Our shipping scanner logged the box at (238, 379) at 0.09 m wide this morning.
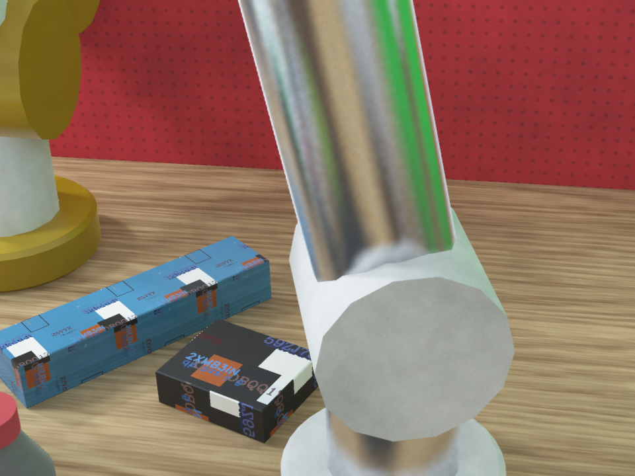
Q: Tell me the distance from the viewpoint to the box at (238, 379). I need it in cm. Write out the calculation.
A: Physical size = 9.0 cm (as stated)
Opposite edges: (177, 353), (302, 402)
Size in the image = √((302 - 177)² + (402 - 353)²) = 134 px
Focal length ≈ 1120 px
Depth = focal length · physical size / size in the image = 1120 · 9.0 / 134 = 75.2 cm
